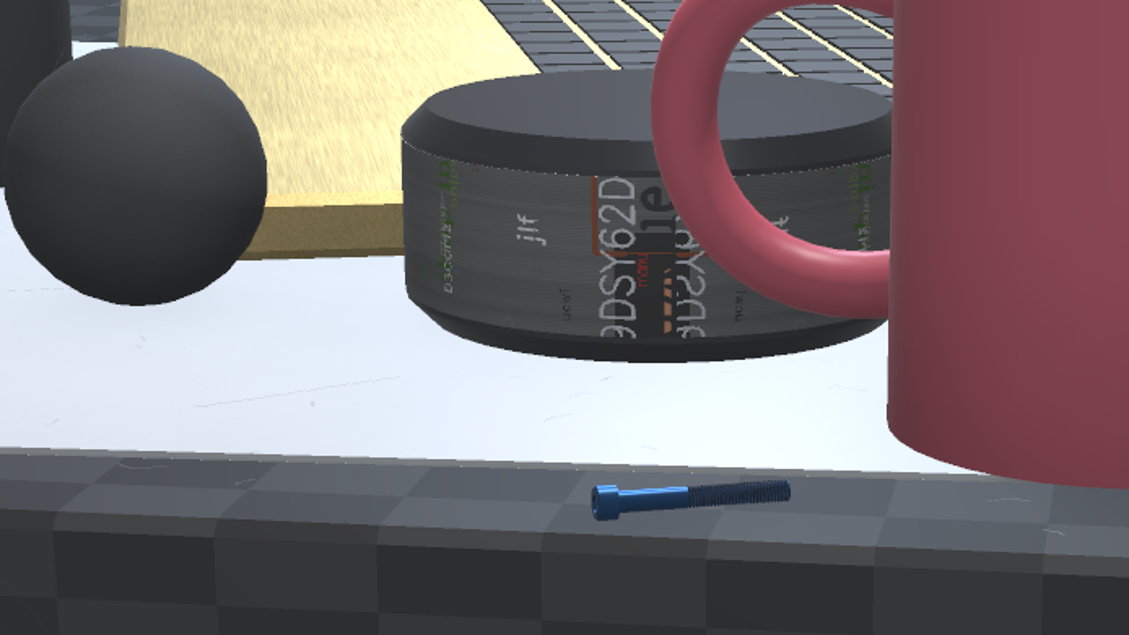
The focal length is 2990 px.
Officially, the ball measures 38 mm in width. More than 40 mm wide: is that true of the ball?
No.

